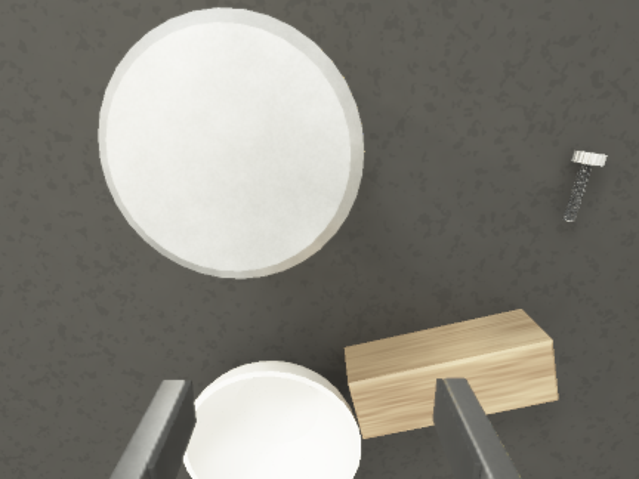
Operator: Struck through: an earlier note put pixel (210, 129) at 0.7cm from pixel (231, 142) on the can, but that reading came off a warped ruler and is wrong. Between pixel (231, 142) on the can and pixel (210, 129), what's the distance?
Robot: approximately 0.6cm
